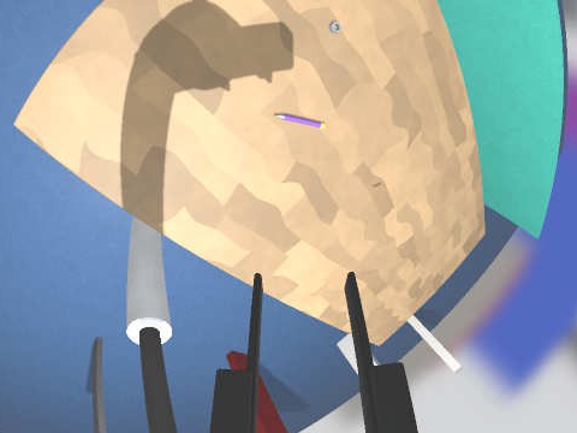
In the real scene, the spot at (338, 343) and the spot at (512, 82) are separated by 245.3cm, point to point.
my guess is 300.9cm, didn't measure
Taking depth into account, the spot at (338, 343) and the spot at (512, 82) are 245.3cm apart.
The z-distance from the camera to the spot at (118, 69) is 25.4cm.
